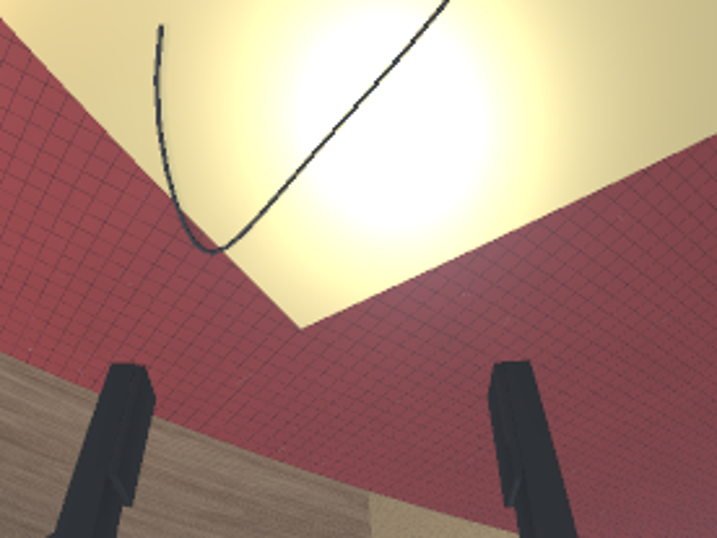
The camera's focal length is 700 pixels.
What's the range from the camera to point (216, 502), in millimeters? ~1896 millimeters
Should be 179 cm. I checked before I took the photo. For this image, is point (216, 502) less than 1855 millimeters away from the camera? yes
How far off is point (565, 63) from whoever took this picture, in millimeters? ~342 millimeters
